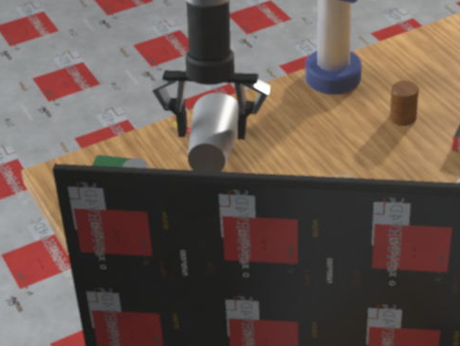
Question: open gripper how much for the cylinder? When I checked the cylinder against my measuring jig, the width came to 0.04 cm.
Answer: About 0.04 m, going by the photo. Is 0.04 cm a typo?

